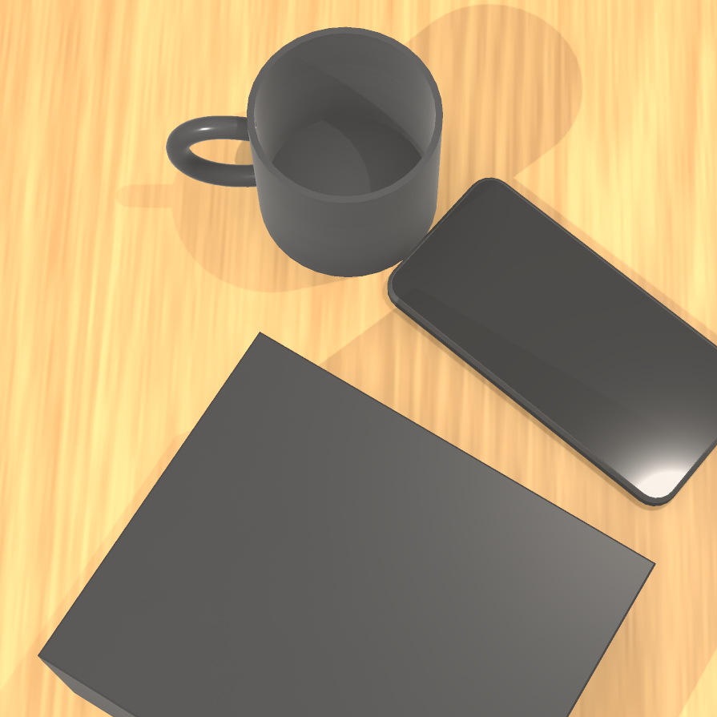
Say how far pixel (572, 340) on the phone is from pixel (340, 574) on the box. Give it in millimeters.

approx 175 mm

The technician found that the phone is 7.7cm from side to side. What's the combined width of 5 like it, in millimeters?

That comes to 385 mm.

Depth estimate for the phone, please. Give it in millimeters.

Depth: 801 mm.

